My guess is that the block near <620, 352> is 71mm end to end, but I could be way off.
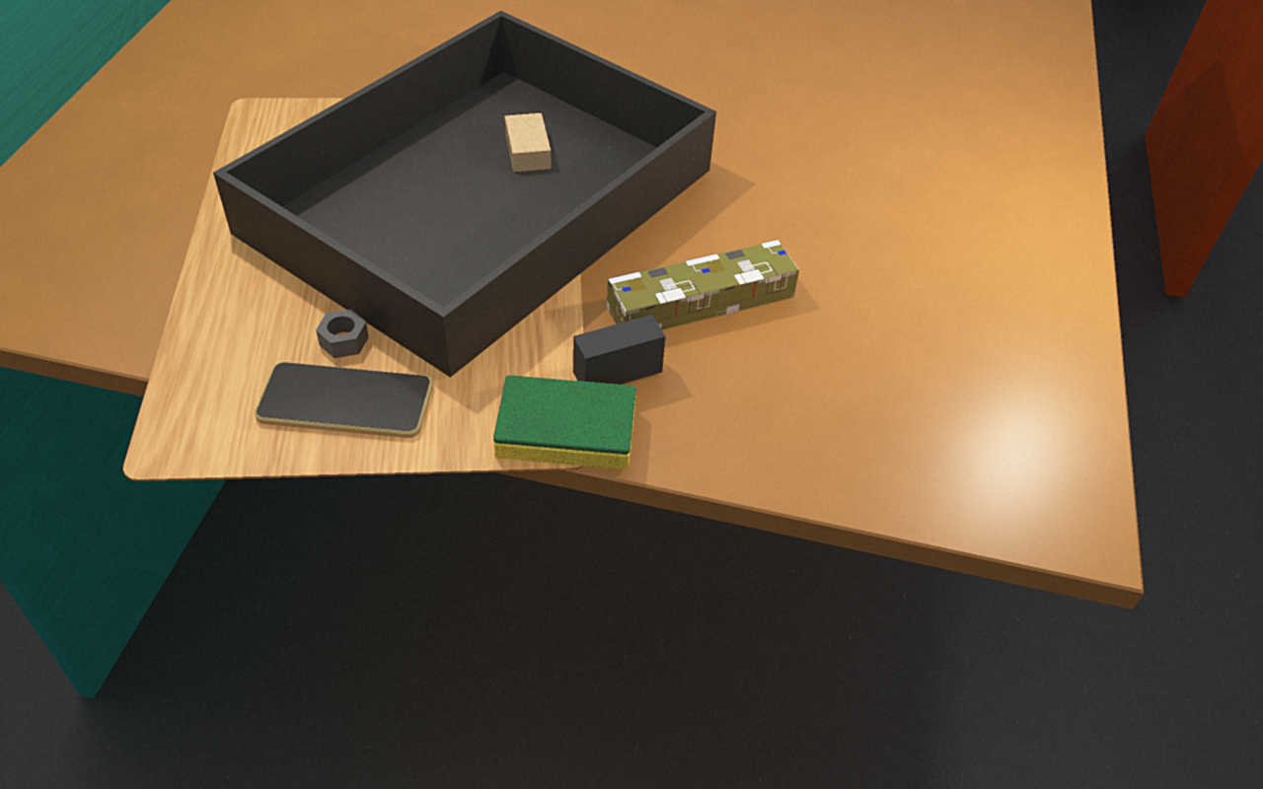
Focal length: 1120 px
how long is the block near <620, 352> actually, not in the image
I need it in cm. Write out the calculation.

Distance ≈ 97.3 cm
Edge pixels: (573, 366), (664, 341)
Apparent size = √((664 - 573)² + (366 - 341)²) = 94 px
Physical size = distance · apparent size / focal length = 97.3 · 94 / 1120 = 8.2 cm
